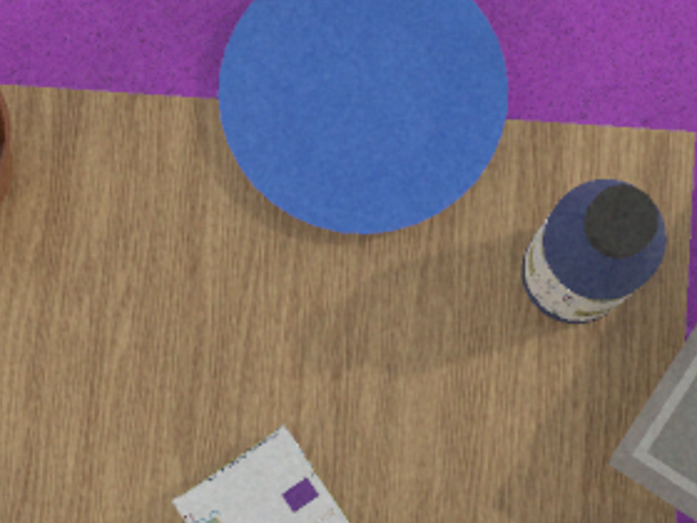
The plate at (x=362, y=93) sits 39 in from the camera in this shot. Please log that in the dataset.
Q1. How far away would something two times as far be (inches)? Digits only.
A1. 78

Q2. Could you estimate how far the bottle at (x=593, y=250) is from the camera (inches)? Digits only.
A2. 33.4

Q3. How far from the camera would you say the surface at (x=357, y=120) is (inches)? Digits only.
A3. 38.9

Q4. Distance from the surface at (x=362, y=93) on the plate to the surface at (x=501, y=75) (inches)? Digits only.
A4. 2.8

